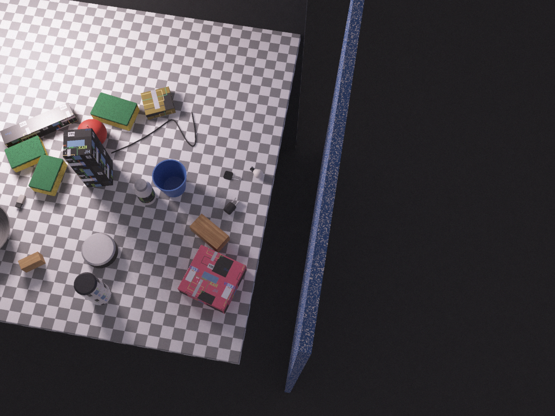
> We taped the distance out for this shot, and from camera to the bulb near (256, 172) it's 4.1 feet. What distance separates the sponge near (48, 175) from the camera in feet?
4
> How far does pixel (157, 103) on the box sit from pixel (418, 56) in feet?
3.7
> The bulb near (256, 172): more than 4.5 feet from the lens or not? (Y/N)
N
